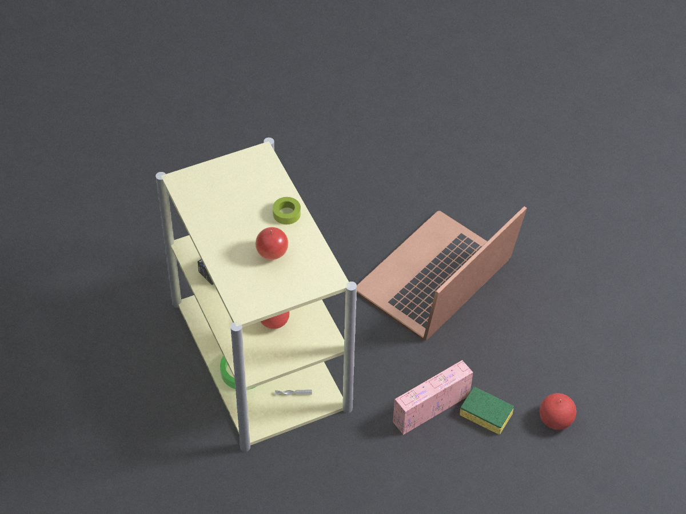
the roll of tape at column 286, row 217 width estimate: 5 centimetres
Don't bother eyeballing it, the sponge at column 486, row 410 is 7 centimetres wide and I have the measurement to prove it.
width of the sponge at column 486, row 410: 7 centimetres
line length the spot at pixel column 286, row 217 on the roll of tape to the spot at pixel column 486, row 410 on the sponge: 62 centimetres
